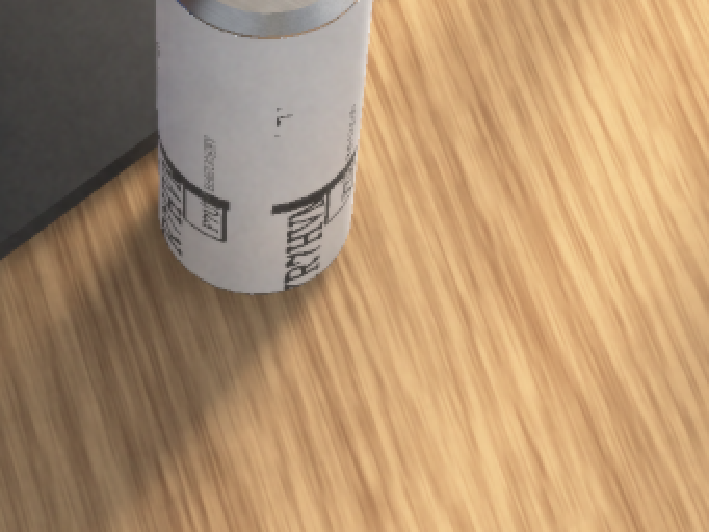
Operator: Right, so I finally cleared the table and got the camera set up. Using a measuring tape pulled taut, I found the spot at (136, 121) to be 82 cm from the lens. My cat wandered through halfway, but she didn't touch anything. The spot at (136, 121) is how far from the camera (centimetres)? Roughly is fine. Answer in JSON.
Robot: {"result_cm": 82}
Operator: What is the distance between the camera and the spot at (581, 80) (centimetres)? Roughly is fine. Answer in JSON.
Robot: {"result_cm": 84}
